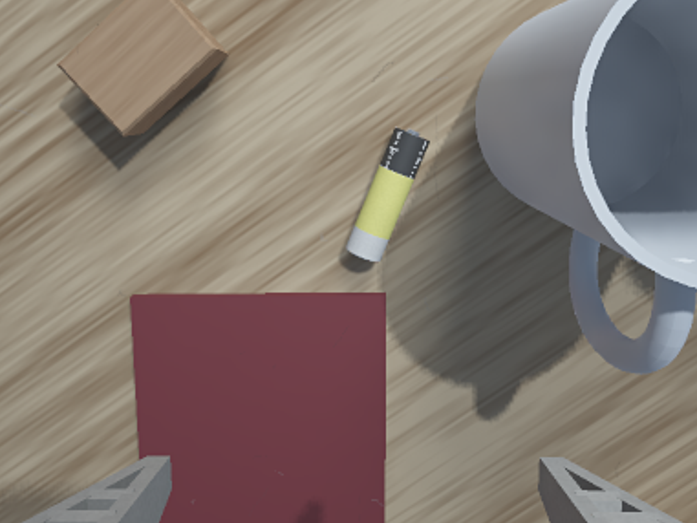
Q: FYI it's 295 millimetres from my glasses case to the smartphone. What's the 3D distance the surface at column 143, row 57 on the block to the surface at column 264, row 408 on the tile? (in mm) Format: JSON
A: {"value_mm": 143}
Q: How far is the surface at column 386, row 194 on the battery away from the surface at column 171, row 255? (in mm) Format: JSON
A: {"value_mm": 89}
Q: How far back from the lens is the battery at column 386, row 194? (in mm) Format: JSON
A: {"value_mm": 250}
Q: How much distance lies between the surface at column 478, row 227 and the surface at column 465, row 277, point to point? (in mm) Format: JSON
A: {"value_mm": 21}
